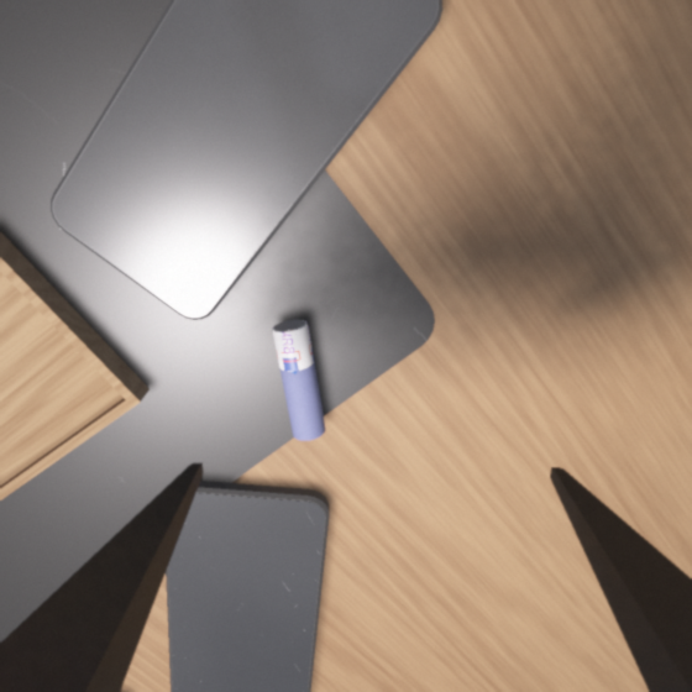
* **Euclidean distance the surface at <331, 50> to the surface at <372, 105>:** 2 cm
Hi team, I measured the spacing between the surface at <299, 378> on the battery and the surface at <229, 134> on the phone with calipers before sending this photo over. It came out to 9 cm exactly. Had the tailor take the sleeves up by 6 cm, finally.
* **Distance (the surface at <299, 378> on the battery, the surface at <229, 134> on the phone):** 9 cm
